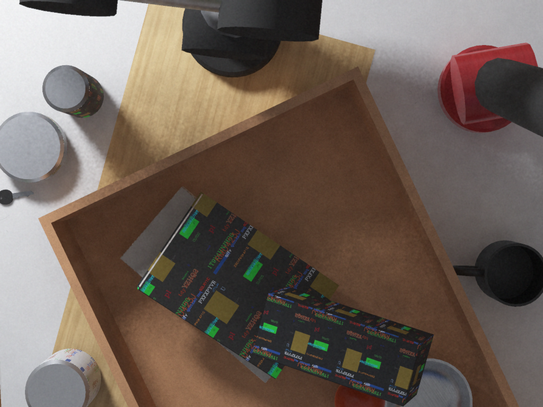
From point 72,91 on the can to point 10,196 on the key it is 20cm.
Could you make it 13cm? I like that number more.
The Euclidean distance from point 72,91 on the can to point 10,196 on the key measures 20cm.
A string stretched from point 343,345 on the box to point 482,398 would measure 26cm.
